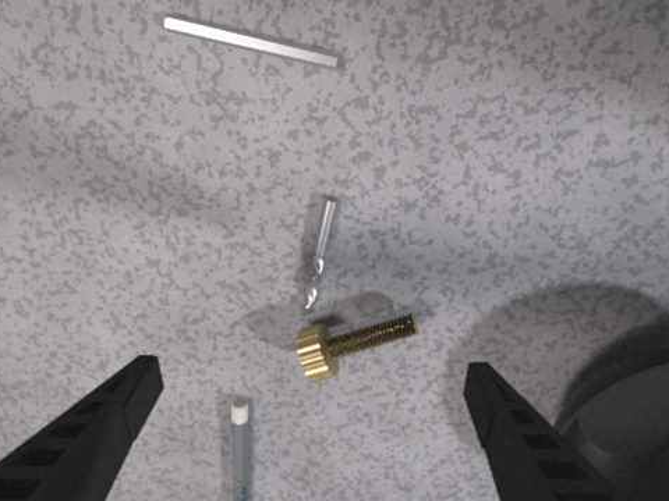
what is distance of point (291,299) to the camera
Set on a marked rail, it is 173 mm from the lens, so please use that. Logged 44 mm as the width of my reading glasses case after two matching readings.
173 mm
